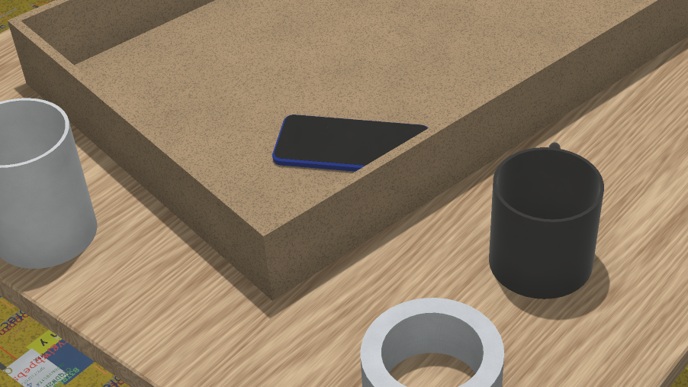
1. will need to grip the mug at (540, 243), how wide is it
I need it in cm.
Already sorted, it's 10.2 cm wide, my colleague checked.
10.2
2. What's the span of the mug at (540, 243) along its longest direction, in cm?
15.2
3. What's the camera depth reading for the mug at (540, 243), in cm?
109
